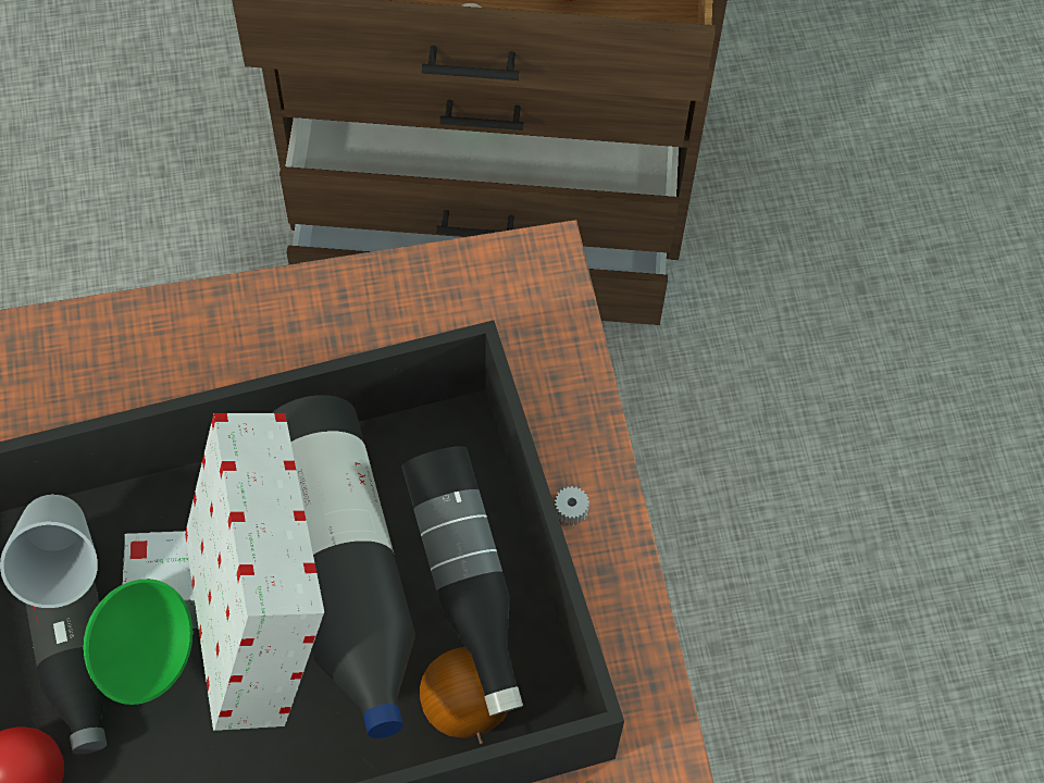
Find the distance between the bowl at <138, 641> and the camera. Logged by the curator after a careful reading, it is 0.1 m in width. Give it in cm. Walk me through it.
Physical span = 10.0 cm (your figure)
Edge pixels: (95, 683), (182, 597)
Span in pixels = √((182 − 95)² + (683 − 597)²) = 122 px
Focal length ≈ 1800 px
Distance = focal length × physical span / span in pixels = 1800 × 10.0 / 122 = 147.5 cm
